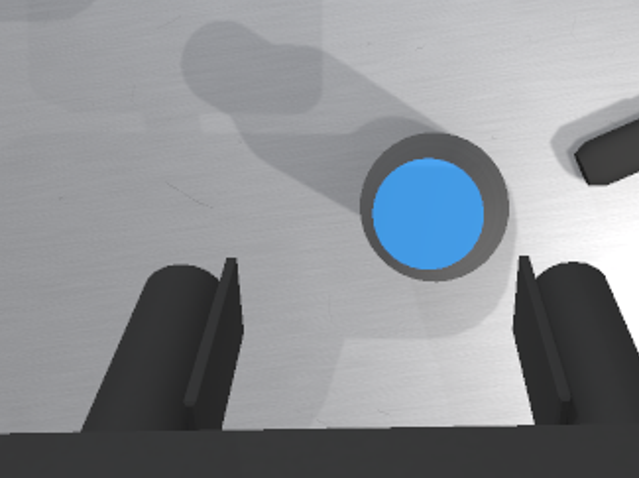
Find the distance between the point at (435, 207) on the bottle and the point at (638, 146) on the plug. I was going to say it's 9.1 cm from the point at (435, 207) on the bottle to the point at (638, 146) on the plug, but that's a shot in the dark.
roughly 12.1 cm
